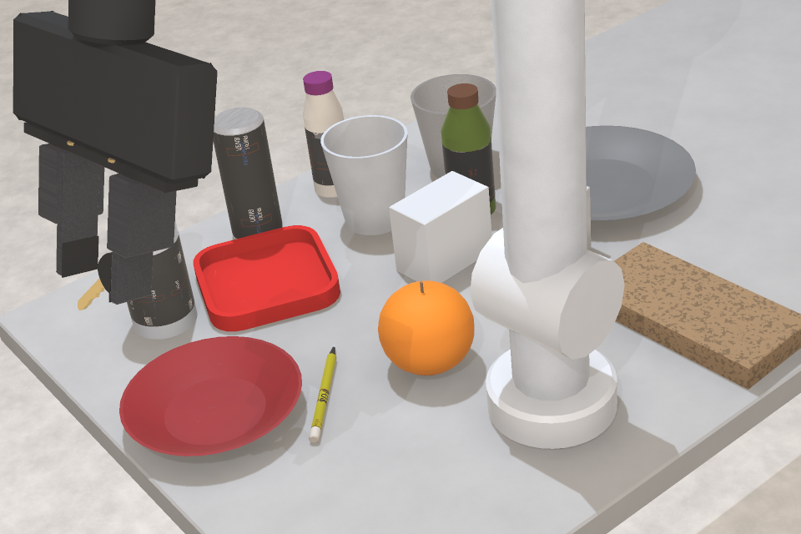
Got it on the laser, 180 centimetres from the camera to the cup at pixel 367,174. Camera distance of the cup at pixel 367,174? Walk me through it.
Distance from the camera: about 180.0 cm, as given
So the depth is 180.0 cm.
